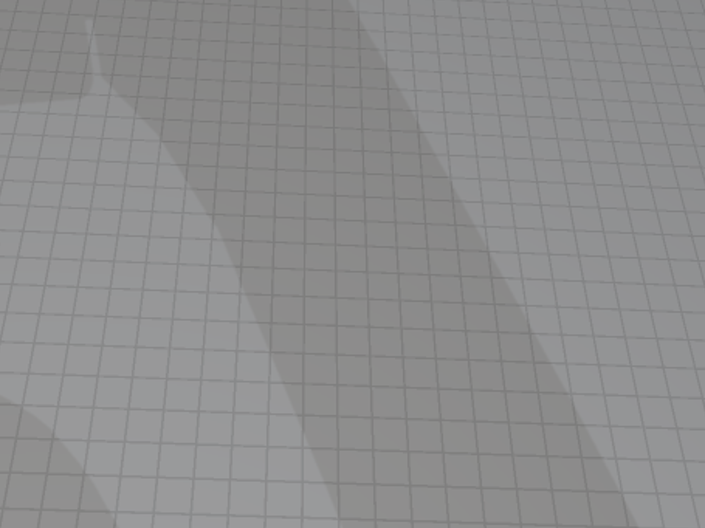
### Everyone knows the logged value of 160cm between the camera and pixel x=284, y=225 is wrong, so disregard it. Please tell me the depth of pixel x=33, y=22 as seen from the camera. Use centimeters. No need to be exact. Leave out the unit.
30

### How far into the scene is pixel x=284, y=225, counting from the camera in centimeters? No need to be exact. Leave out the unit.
27

